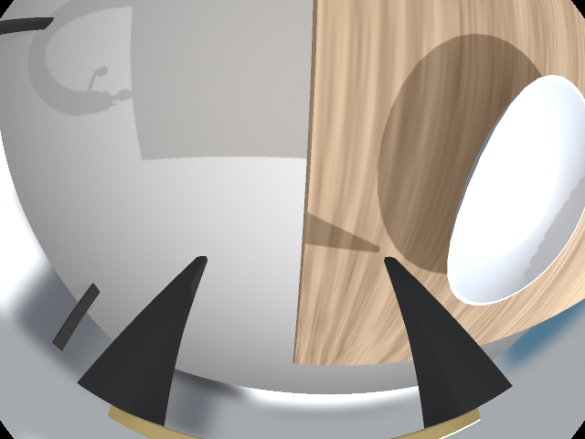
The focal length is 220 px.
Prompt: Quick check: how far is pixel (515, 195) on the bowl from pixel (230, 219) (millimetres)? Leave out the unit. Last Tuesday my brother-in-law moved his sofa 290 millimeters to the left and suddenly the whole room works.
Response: 1262

